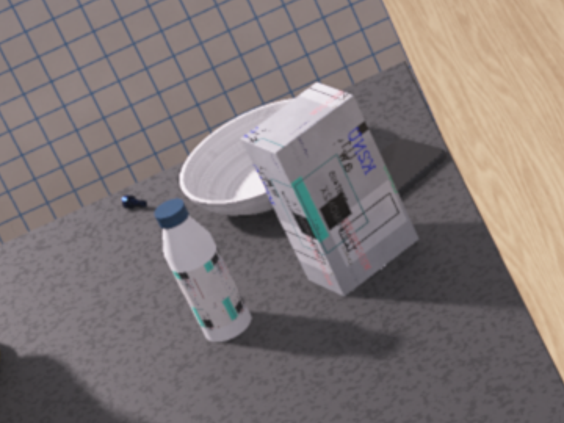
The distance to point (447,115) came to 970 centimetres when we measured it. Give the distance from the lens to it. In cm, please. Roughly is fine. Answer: 970 centimetres
